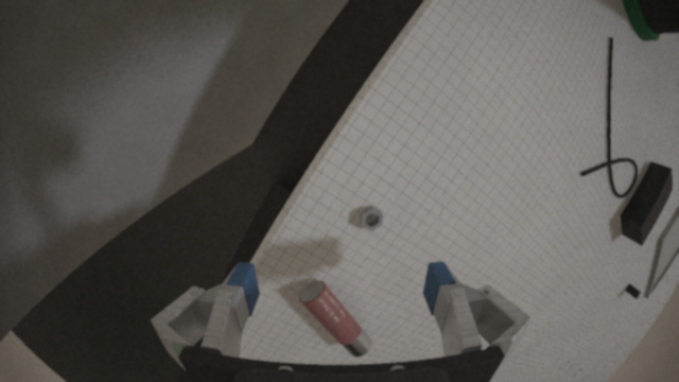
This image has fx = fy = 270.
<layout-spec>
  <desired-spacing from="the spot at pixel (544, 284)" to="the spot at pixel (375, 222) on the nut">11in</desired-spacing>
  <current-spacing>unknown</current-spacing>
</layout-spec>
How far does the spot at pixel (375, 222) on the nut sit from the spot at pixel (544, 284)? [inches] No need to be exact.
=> 8in.
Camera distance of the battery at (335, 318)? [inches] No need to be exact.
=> 7in.
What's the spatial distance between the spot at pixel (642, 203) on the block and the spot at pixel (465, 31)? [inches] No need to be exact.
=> 12in.
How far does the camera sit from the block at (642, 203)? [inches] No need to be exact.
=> 7in.
